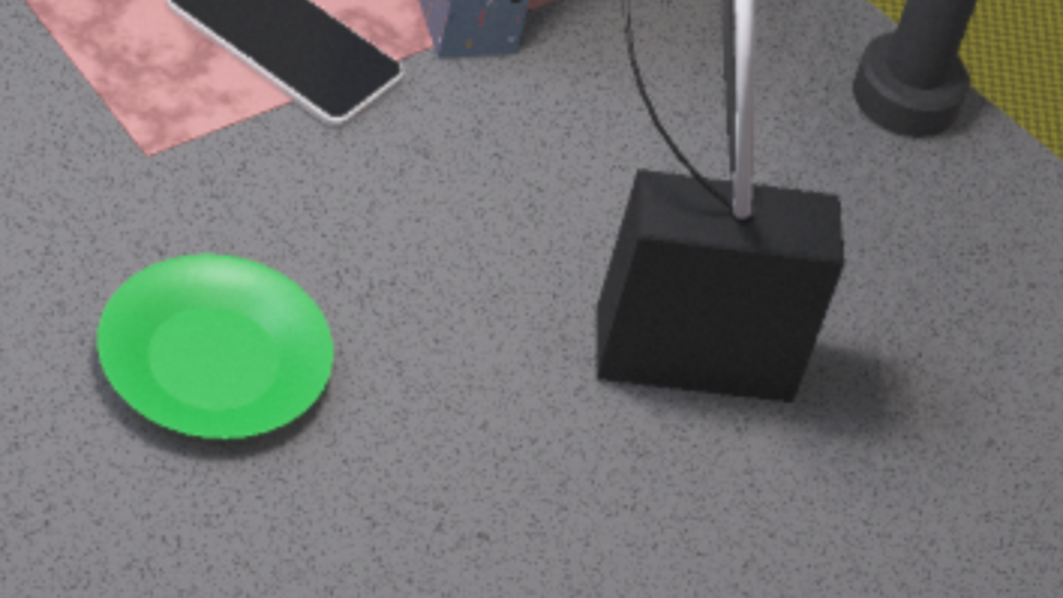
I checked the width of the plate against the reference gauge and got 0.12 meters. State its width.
No need to estimate: it's 0.12 meters.
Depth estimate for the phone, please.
1.86 meters.
